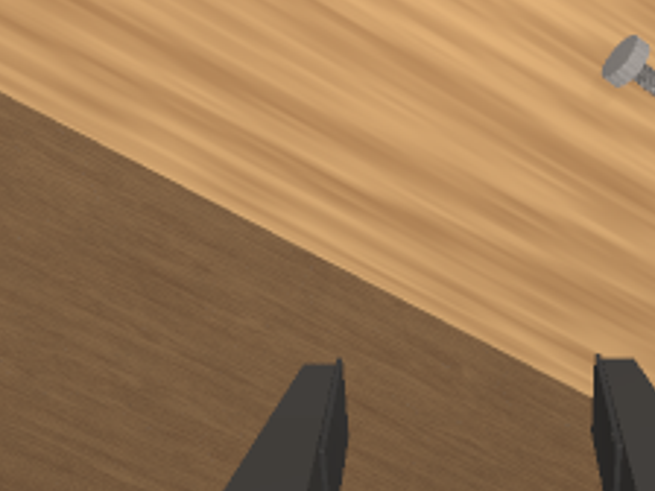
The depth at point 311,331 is 118 centimeters.
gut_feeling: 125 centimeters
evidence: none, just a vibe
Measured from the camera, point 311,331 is 118 centimeters away.
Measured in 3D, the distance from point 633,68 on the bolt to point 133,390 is 105 centimeters.
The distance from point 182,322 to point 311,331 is 16 centimeters.
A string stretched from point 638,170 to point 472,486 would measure 102 centimeters.
